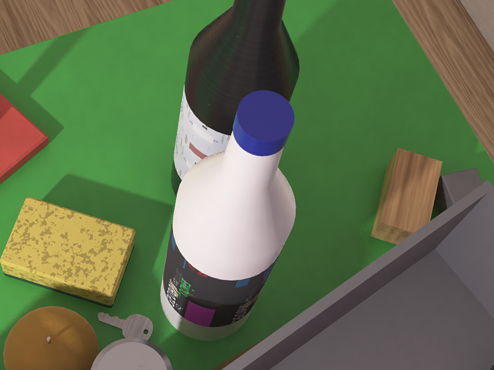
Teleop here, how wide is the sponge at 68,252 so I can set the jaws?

Approximately 0.064 m.

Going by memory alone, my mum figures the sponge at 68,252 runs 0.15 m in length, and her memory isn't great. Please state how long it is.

Approximately 0.093 m.

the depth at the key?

Approximately 0.715 m.

